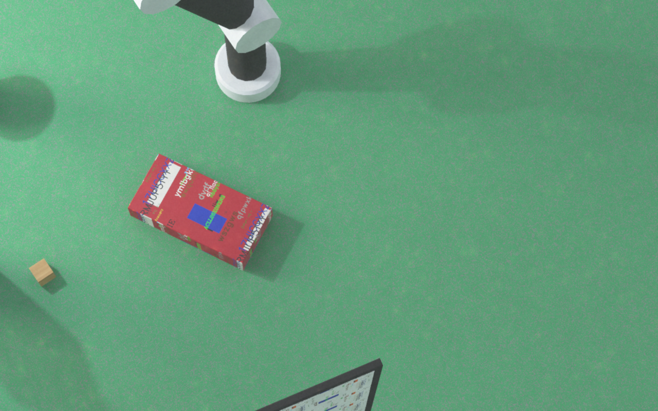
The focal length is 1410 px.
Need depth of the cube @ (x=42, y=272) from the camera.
1.84 m
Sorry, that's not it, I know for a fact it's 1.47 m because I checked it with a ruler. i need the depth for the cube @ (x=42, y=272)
1.47 m
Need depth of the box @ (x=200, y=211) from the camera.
1.48 m
